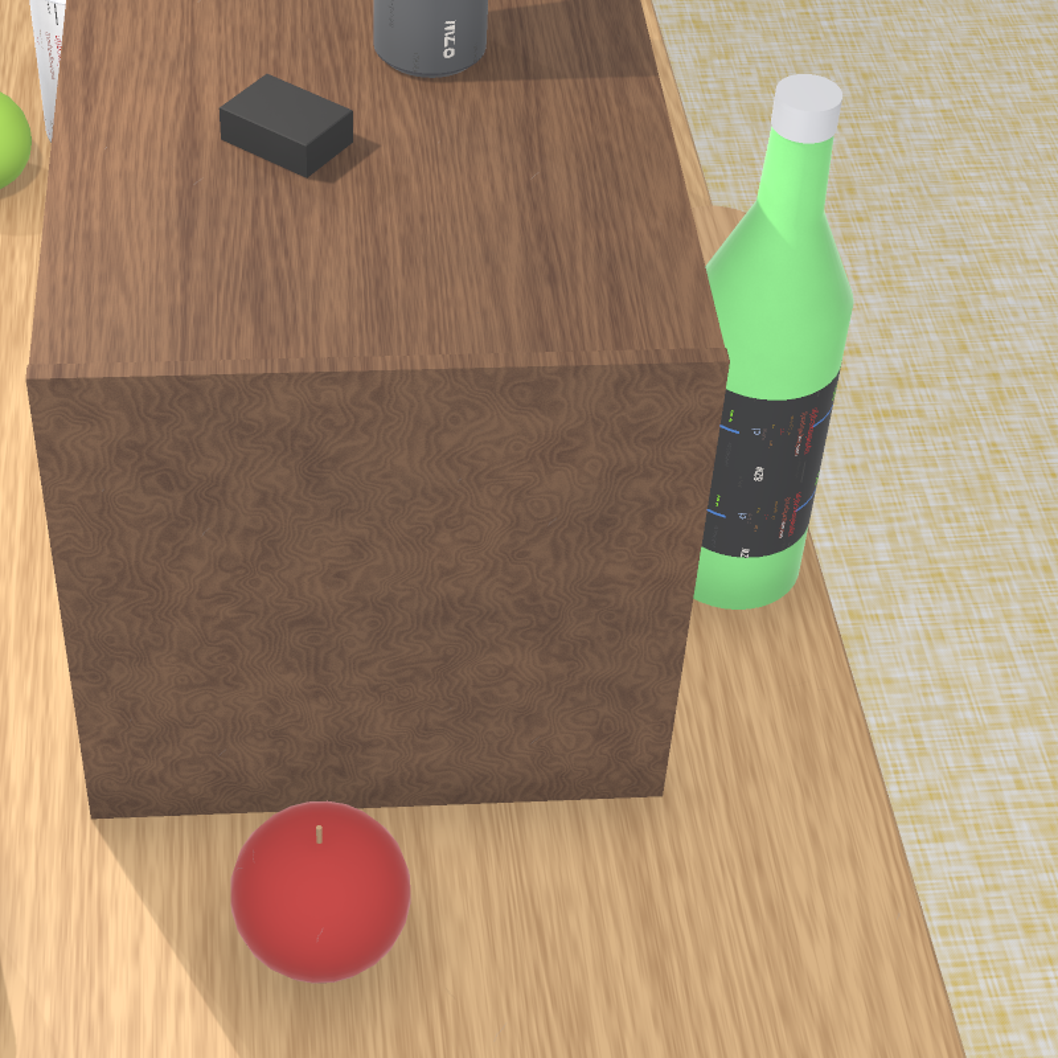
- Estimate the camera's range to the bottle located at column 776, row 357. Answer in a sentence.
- Seen from the camera, the bottle located at column 776, row 357 lies at a depth of 1.037 meters.
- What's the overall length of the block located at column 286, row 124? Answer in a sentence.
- The span of the block located at column 286, row 124 along its longest direction is 0.054 meters.
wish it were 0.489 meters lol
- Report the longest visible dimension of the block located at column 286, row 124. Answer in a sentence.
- Along its longest axis, the block located at column 286, row 124 measures 0.054 meters.
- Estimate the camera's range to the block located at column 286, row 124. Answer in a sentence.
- Measured from the camera, the block located at column 286, row 124 is 0.948 meters away.
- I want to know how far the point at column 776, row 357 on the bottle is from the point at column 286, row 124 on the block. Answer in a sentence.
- The 3D distance between the point at column 776, row 357 on the bottle and the point at column 286, row 124 on the block comes to 0.261 meters.
